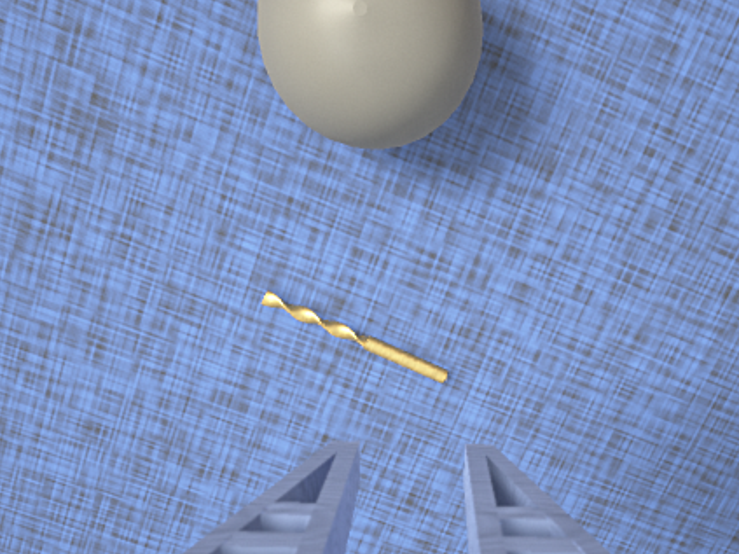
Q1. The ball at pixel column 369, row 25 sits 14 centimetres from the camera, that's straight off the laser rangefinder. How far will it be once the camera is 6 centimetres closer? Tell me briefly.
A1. That would be 8 centimetres.

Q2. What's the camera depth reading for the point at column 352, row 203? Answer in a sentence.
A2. The camera sees the point at column 352, row 203 at a depth of 20.4 centimetres.

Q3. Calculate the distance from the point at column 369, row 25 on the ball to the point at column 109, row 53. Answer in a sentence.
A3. From the point at column 369, row 25 on the ball to the point at column 109, row 53 it is 10.1 centimetres.

